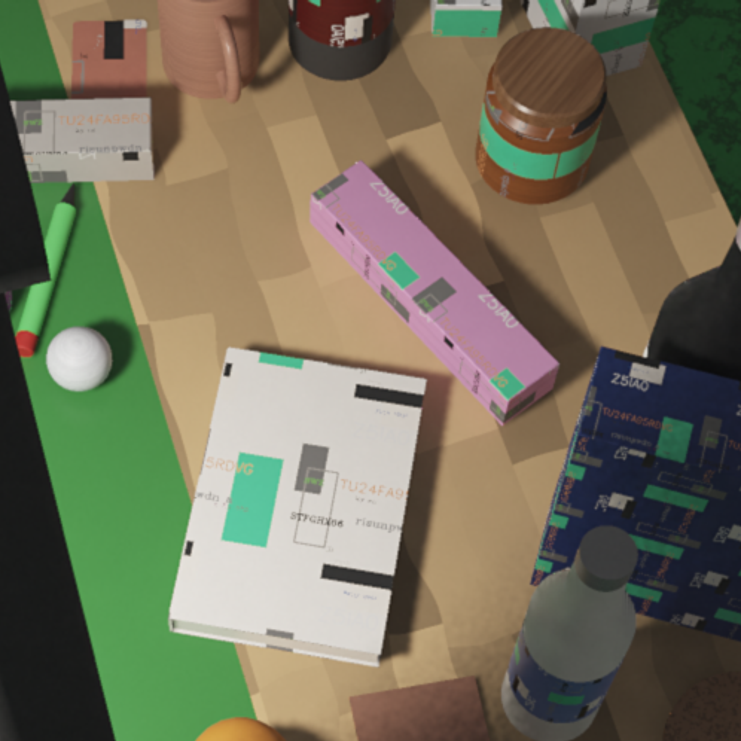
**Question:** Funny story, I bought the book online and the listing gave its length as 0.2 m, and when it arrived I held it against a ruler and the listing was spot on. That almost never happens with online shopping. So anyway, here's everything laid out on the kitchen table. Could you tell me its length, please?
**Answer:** 0.2 m

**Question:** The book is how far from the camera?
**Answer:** 1.26 m

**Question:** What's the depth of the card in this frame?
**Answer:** 1.45 m

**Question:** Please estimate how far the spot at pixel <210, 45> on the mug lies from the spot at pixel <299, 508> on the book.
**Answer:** 0.35 m

